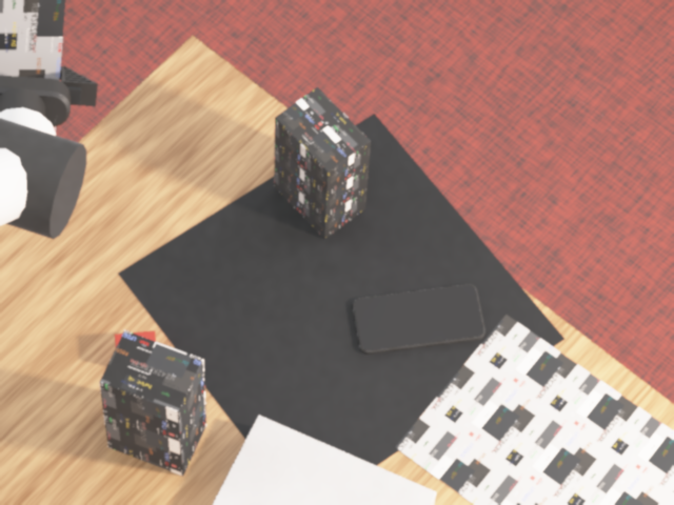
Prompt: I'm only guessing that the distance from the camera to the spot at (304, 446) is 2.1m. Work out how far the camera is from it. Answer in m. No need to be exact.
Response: 2.7m

